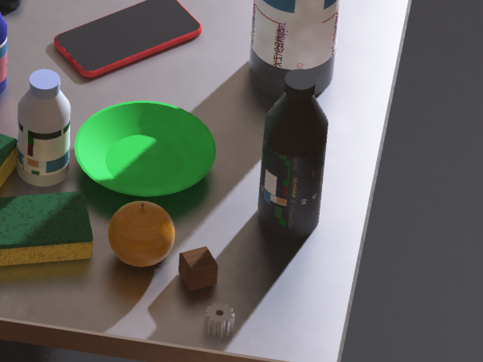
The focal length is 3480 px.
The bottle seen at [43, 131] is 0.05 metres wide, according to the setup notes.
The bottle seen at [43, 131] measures 0.05 metres across.
